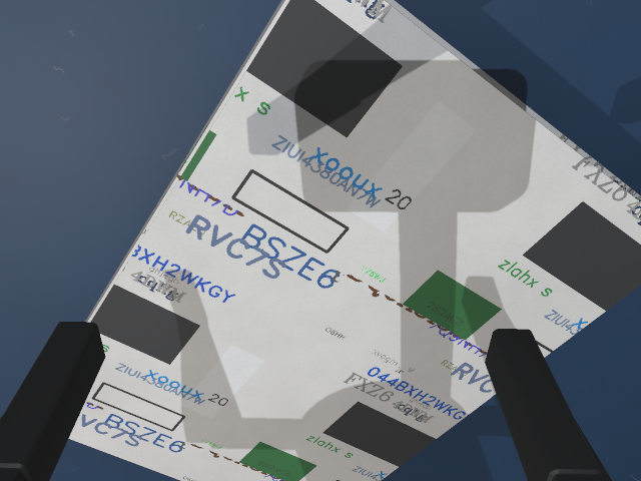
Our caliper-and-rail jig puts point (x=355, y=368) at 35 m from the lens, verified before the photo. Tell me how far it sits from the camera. It looks closer to 0.22 m, so I'd double-check that 35 m.
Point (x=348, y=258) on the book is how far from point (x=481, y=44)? 0.08 m
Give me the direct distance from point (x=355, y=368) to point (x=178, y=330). 0.072 m
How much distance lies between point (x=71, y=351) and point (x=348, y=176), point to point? 0.094 m
